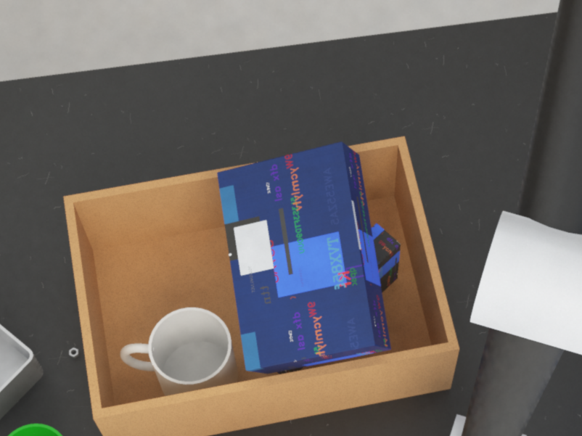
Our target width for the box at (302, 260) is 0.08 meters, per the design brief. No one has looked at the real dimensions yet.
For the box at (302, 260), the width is 0.15 meters.
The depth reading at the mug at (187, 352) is 1.43 meters.
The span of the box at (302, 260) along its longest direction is 0.22 meters.
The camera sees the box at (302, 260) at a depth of 1.28 meters.
